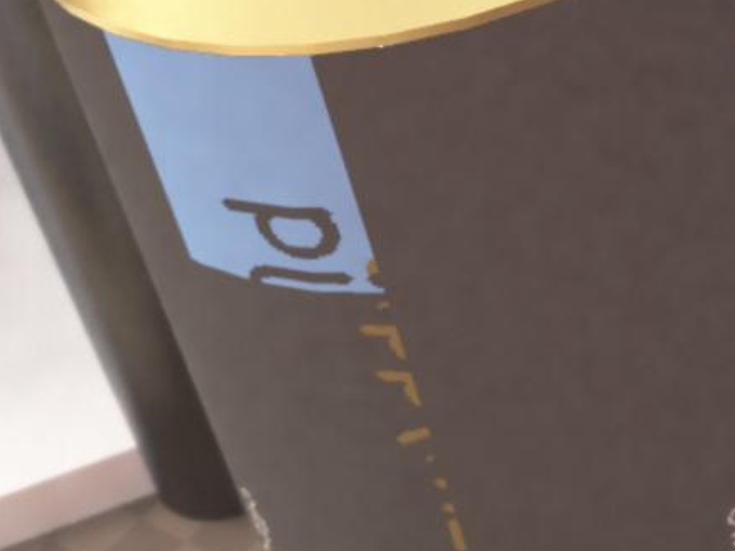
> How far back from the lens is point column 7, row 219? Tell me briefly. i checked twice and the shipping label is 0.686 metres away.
Roughly 0.341 metres from the viewpoint.
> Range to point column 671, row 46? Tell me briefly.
Its depth is about 0.179 metres.
